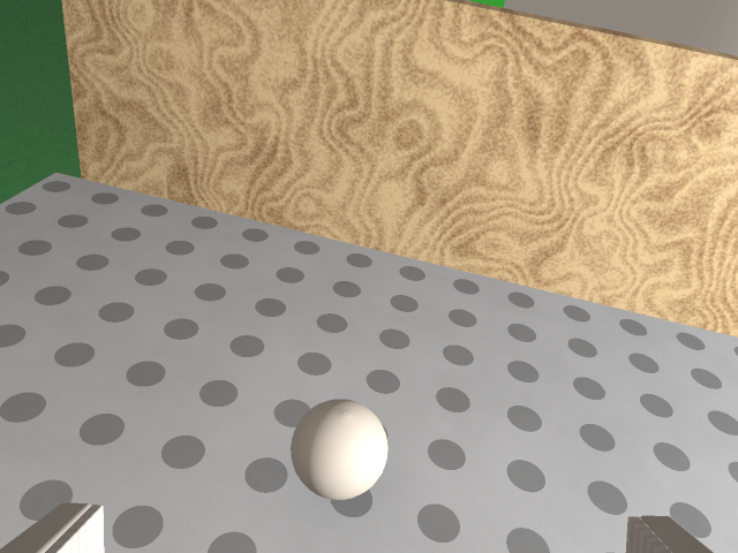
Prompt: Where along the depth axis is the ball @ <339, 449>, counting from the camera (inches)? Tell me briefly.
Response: The scene depth at the ball @ <339, 449> is 9 inches.

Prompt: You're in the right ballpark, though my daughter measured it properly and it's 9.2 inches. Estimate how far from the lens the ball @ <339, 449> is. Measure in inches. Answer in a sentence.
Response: The distance from the camera to the ball @ <339, 449> is 9.2 inches.

